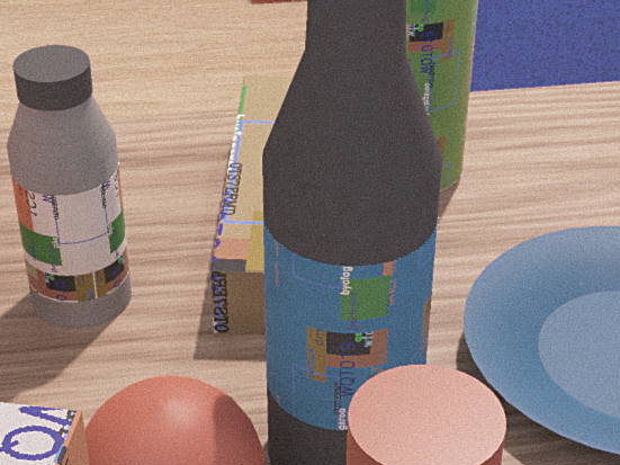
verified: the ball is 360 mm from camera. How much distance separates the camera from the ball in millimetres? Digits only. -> 360
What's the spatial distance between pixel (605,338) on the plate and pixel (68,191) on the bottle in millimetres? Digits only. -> 198
